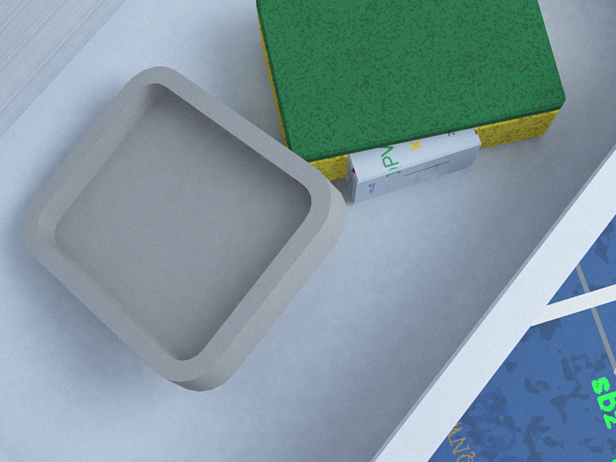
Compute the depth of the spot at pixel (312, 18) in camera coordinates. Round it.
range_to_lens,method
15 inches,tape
15 inches
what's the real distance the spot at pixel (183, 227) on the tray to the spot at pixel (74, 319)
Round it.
about 2 inches
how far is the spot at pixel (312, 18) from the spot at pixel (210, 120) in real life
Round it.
about 2 inches
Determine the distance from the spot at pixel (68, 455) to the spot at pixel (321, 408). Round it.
about 3 inches
